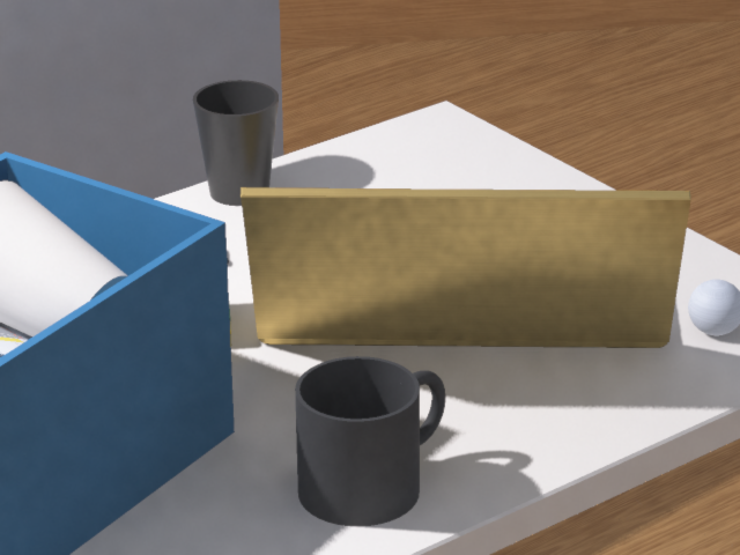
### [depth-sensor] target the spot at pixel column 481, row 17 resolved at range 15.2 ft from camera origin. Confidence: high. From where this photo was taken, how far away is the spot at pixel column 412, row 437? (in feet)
The depth is 5.5 ft.

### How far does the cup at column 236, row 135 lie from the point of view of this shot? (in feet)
6.7 ft.

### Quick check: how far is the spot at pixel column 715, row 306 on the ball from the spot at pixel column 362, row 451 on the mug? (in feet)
I get 1.2 ft.

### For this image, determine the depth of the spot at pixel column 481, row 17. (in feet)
15.2 ft from the camera.

